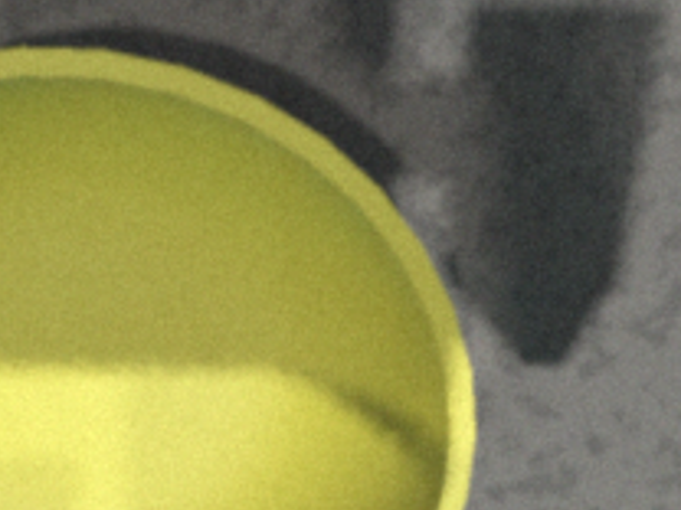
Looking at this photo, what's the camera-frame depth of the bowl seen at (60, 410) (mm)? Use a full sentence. Relative to the camera, the bowl seen at (60, 410) sits at a depth of 164 millimeters.
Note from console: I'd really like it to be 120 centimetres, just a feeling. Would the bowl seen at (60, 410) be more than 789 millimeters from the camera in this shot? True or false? false
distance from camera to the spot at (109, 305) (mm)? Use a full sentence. Relative to the camera, the spot at (109, 305) sits at a depth of 159 millimeters.
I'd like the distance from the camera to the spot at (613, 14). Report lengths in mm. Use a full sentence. The spot at (613, 14) has a depth from the camera of 158 millimeters.
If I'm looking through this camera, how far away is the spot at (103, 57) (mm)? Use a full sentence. The camera depth at the spot at (103, 57) is 124 millimeters.
